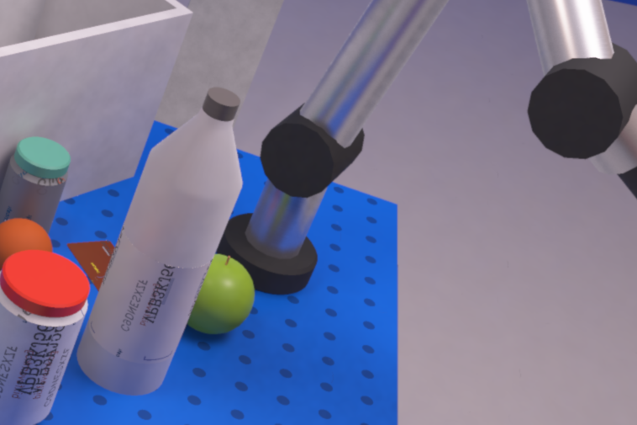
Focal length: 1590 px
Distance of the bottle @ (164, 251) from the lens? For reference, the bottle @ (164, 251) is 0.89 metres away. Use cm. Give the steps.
Depth = 89.0 cm (as stated)
No estimate is needed, so the answer is 89.0 cm.
